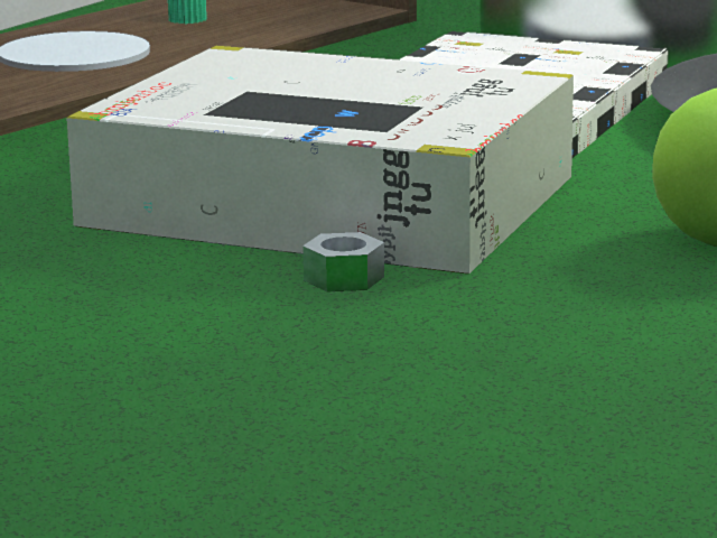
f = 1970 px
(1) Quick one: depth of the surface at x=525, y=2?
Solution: Approximately 1278 mm
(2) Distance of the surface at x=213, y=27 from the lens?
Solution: Approximately 1368 mm
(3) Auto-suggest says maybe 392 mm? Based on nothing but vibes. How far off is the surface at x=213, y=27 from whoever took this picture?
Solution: Approximately 1368 mm
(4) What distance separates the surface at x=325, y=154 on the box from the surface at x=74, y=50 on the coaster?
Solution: Approximately 424 mm
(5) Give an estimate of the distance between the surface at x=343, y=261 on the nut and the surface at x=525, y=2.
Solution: Approximately 450 mm
